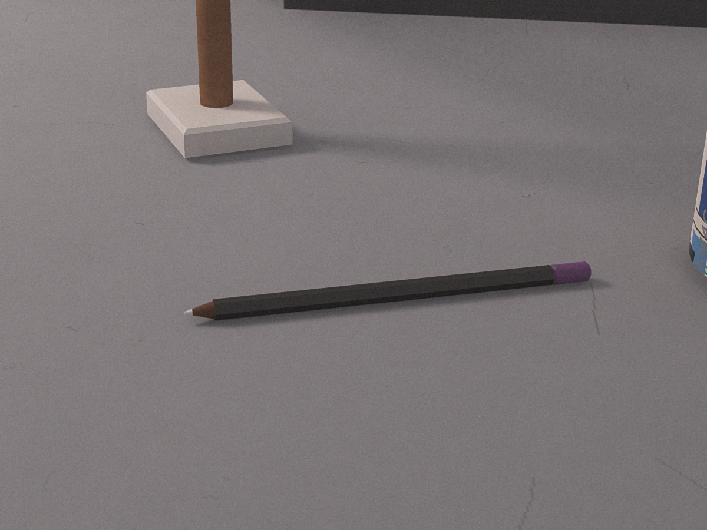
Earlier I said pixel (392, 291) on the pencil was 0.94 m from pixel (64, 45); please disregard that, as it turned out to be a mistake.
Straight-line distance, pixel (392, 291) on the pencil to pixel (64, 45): 0.38 m.
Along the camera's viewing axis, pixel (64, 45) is 0.71 m out.
